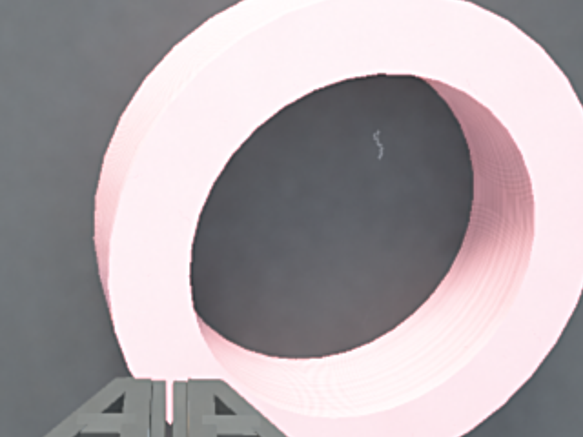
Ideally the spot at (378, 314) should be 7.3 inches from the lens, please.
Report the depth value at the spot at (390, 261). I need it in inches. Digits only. 8.1
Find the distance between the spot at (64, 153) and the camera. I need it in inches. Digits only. 6.6
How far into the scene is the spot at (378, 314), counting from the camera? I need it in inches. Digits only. 8.2
